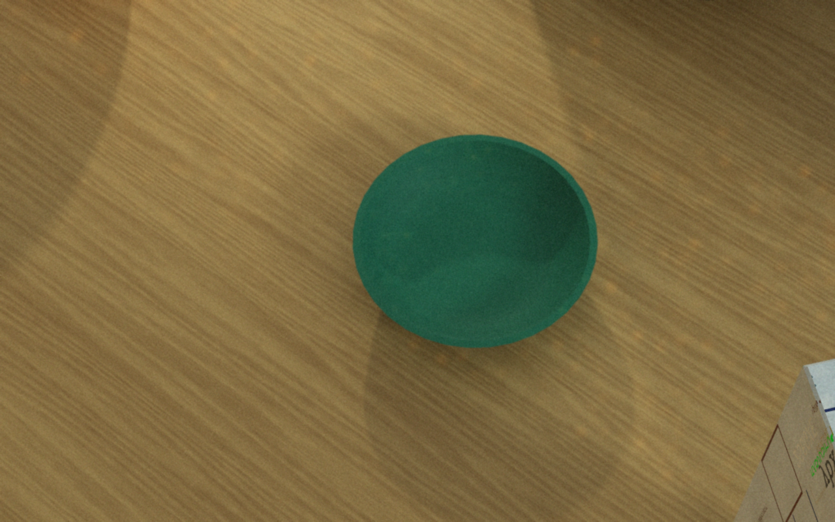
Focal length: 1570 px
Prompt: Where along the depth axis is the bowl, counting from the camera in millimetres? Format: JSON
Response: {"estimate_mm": 631}

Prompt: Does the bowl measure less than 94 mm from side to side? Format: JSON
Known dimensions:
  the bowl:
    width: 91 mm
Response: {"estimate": true}

